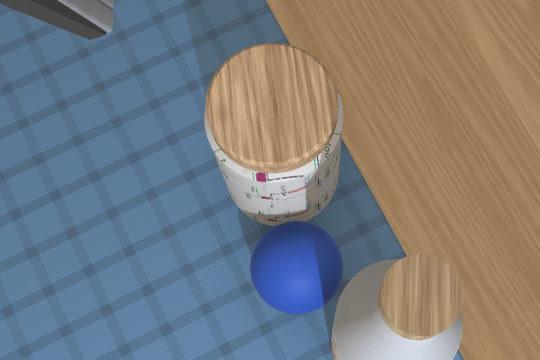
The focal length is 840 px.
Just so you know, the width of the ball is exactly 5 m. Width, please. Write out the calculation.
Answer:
5 m can't be right, so I'll go by the picture.
Distance ~ 50.1 cm
Edges: (250, 267), (342, 267)
Apparent span = 342 - 250 = 92 px
True span = distance * apparent span / focal length = 50.1 * 92 / 840 = 5.5 cm
